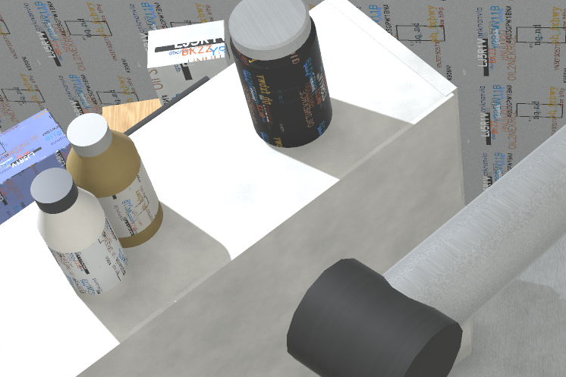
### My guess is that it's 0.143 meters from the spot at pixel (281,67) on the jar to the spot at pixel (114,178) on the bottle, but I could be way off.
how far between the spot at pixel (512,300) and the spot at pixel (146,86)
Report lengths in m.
0.735 meters

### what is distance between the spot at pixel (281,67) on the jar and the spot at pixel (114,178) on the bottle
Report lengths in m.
0.146 meters

